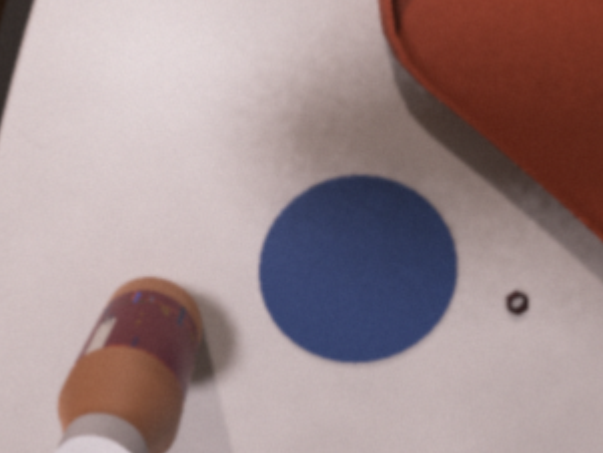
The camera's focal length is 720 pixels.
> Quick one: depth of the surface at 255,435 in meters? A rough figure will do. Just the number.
0.34
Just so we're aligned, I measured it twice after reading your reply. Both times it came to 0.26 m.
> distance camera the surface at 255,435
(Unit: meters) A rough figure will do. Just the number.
0.26
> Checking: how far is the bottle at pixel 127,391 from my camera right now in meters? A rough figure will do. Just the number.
0.18
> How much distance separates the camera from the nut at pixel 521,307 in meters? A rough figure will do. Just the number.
0.24
